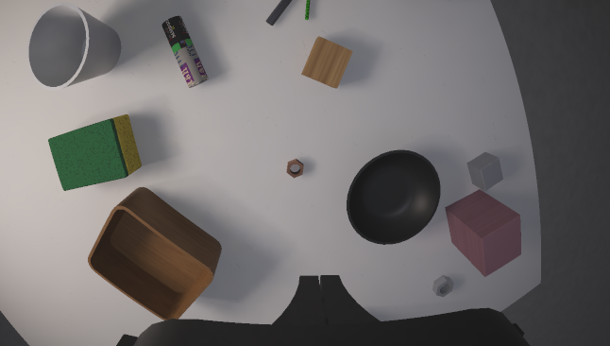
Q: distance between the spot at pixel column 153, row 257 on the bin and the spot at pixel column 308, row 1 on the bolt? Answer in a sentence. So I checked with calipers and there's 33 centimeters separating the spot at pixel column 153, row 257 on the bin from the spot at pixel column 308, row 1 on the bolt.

In the real scene, the spot at pixel column 153, row 257 on the bin and the spot at pixel column 308, row 1 on the bolt are separated by 33 centimeters, point to point.

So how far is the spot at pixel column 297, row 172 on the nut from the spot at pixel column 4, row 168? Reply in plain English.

Straight-line distance, the spot at pixel column 297, row 172 on the nut to the spot at pixel column 4, row 168: 40.7 centimeters.

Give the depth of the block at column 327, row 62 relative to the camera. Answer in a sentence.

Seen from the camera, the block at column 327, row 62 lies at a depth of 26.5 centimeters.

